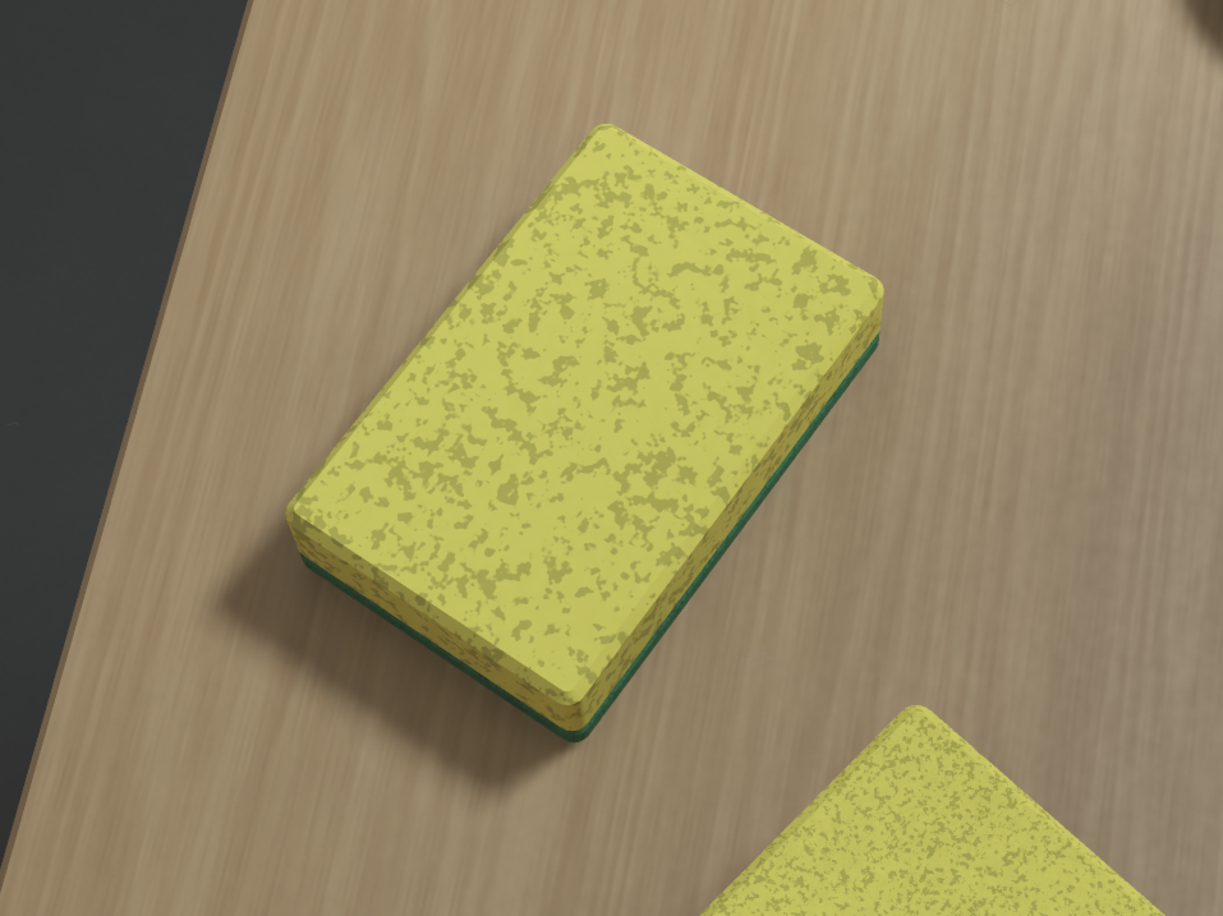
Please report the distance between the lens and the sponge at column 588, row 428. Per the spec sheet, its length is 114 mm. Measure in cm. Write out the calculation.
Real span = 11.4 cm (as stated)
Edge pixels: (421, 643), (748, 203)
Span in the image = √((748 - 421)² + (643 - 203)²) = 548 px
Focal length ≈ 2730 px
Distance = focal length × real span / span in the image = 2730 × 11.4 / 548 = 56.8 cm
